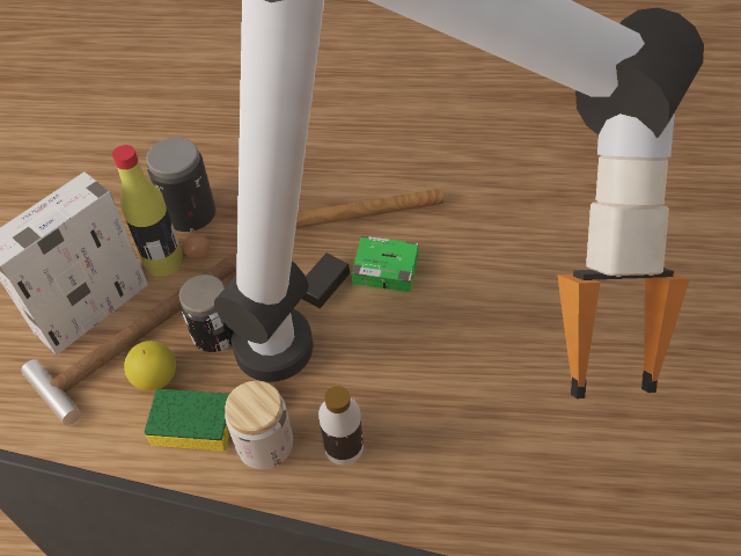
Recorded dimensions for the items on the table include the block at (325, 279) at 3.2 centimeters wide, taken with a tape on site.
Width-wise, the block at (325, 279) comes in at 3.2 centimeters.
